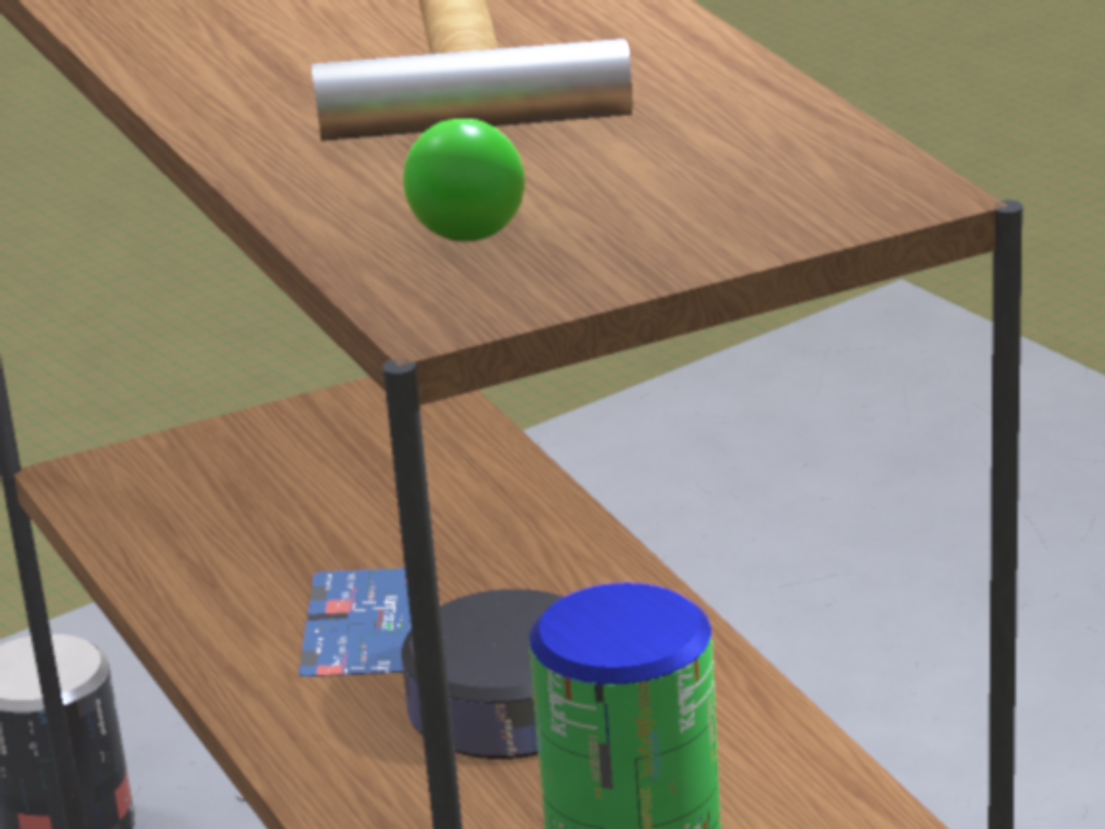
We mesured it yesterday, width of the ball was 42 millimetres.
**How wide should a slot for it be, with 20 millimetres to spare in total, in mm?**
62 millimetres.

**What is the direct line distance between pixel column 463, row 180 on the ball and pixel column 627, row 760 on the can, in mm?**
Around 249 millimetres.

